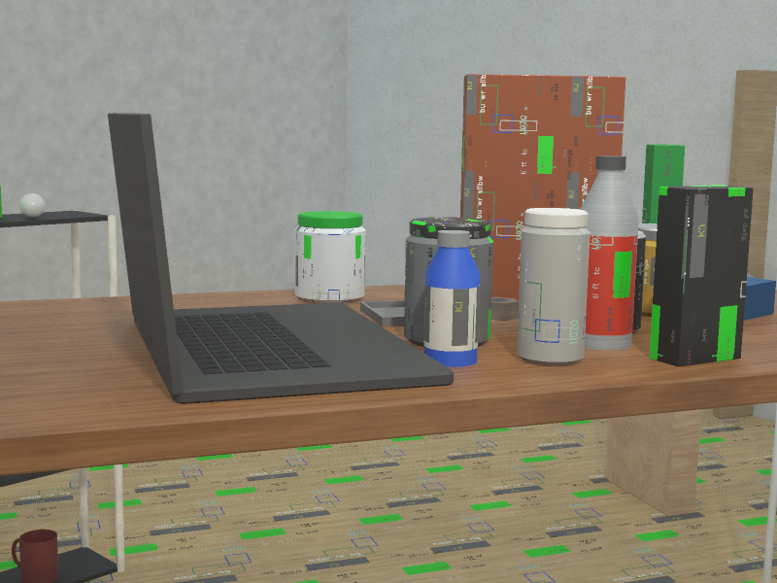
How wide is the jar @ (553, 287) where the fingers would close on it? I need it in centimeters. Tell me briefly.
Roughly 6.2 cm.
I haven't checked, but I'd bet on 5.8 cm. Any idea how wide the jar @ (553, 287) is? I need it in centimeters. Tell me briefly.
I'd say 6.2 cm.
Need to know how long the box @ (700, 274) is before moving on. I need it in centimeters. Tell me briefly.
Approximately 16.9 cm.
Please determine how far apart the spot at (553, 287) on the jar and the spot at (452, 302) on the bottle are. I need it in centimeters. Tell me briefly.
It's about 9.4 cm.
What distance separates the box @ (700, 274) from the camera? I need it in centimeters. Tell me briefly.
Approximately 99 cm.
